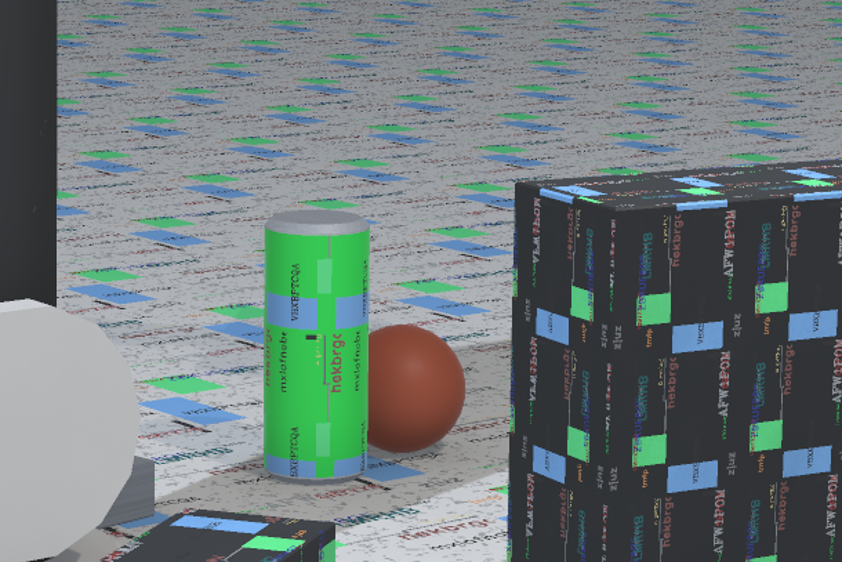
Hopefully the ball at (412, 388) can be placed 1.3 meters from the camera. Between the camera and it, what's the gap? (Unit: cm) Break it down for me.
Real size ≈ 5.2 cm
Endpoints: (369, 388), (464, 388)
Size in the image = 464 - 369 = 95 px
Focal length ≈ 3180 px
Depth = focal length * real size / size in the image = 3180 * 5.2 / 95 = 174.1 cm
